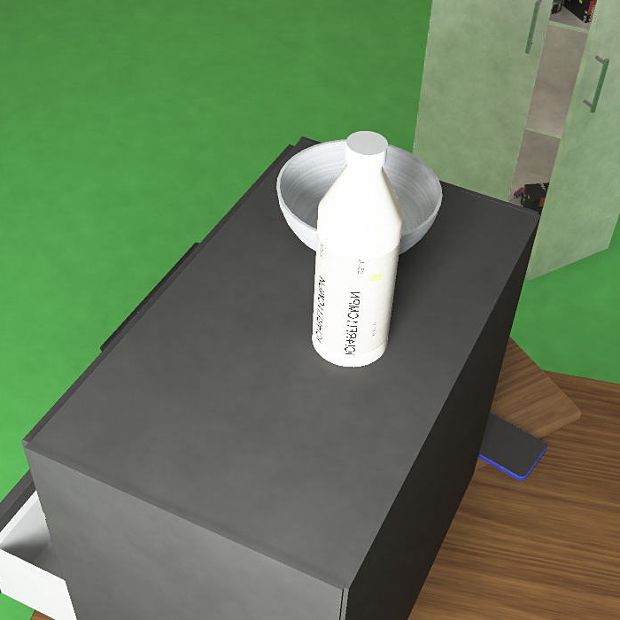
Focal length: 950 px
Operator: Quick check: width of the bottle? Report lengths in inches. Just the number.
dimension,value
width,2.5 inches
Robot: 2.5
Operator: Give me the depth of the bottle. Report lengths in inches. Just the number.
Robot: 28.3
